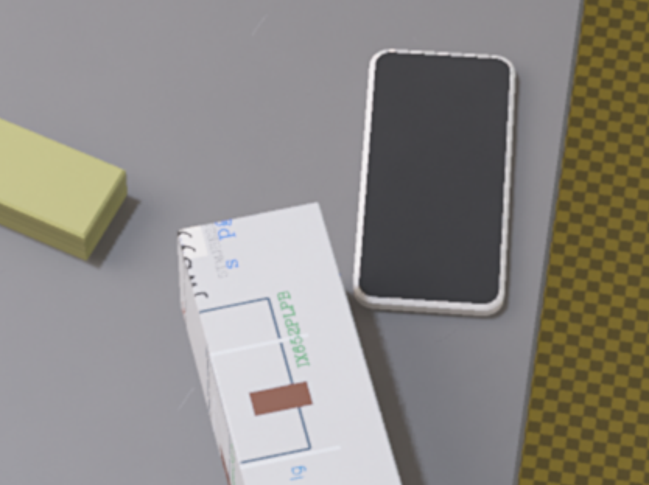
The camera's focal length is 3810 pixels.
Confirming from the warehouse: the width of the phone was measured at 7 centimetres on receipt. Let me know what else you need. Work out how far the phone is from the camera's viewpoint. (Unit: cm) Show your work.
True span ~ 7.0 cm (as stated)
Opposite edges: (361, 178), (507, 186)
Span in pixels = sqrt((507 - 361)**2 + (186 - 178)**2) = 146 px
Depth = focal length * true span / span in pixels = 3810 * 7.0 / 146 = 182.7 cm
